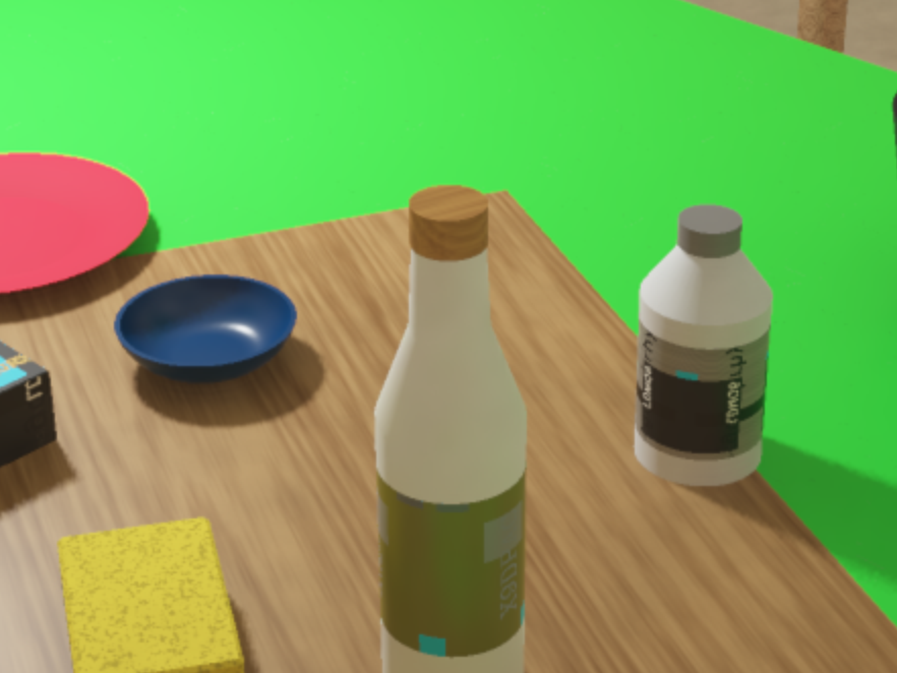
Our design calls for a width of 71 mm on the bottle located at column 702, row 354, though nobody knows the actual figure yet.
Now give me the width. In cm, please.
6
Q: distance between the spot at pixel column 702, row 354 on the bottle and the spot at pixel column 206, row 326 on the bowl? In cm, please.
30.1
